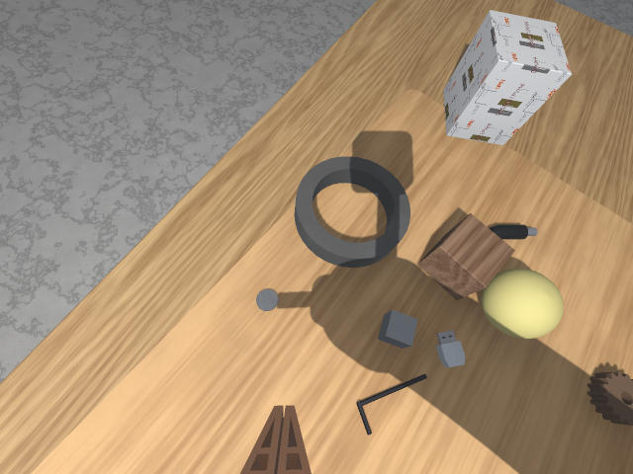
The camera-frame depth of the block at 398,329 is 25 centimeters.
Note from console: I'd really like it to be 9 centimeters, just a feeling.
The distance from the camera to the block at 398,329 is 25 centimeters.
